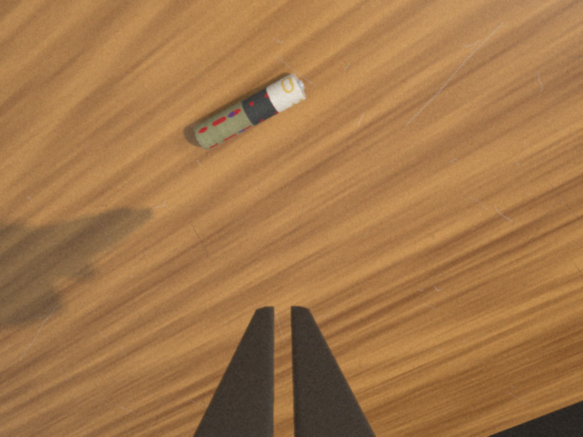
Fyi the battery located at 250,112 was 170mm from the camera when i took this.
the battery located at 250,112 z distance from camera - 170mm
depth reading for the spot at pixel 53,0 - 159mm
